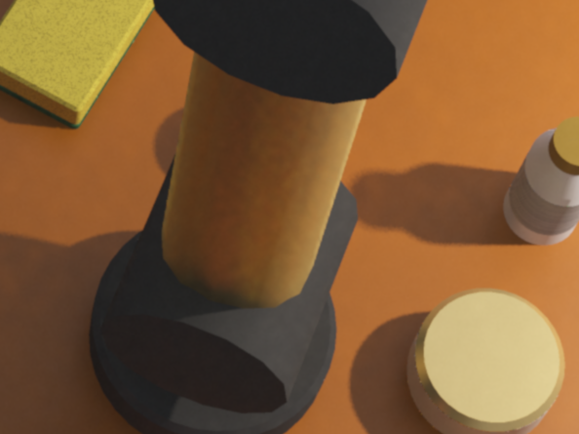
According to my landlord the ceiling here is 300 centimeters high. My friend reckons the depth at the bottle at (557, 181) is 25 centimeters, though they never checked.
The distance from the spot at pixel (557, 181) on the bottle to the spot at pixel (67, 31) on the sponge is 29 centimeters.
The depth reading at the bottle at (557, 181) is 145 centimeters.
